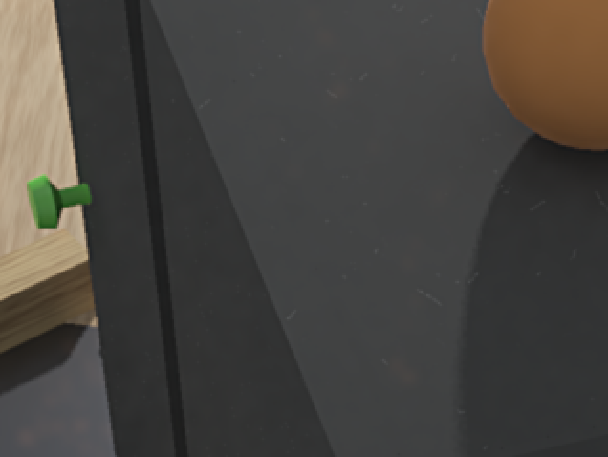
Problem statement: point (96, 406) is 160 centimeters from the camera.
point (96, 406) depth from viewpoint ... 160 centimeters
